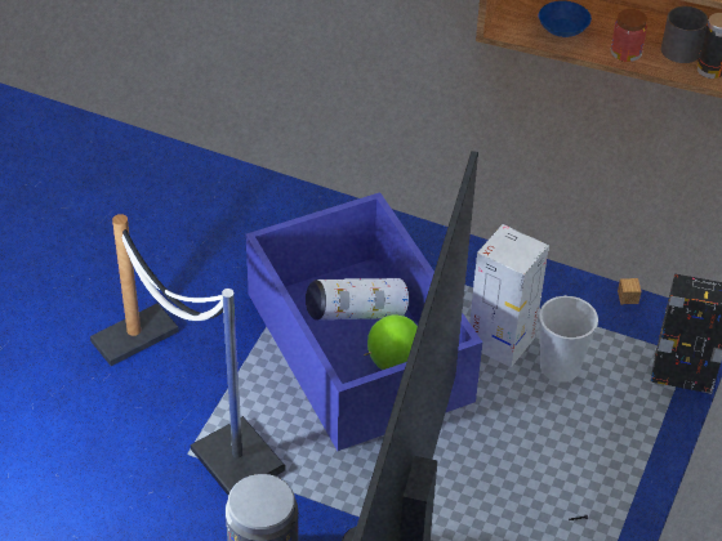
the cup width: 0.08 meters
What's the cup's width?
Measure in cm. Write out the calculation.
Real size = 8.0 cm (given)
No estimate is needed, so the answer is 8.0 cm.
